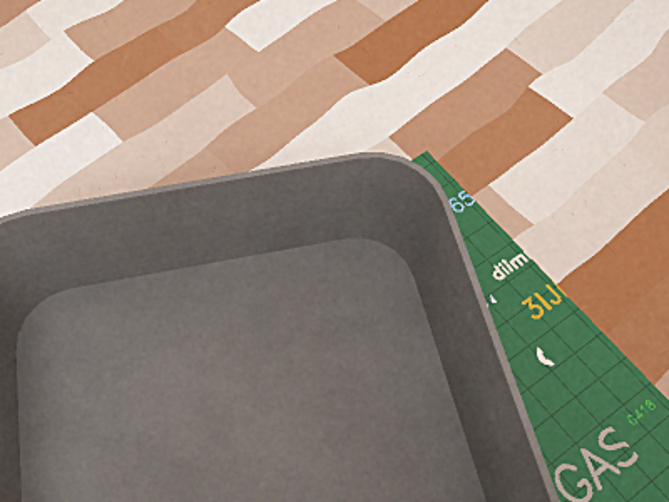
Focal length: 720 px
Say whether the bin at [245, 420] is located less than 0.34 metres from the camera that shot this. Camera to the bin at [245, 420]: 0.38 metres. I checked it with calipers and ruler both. No.
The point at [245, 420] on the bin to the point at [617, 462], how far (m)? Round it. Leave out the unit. 0.2
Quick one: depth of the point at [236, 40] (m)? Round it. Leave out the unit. 0.51
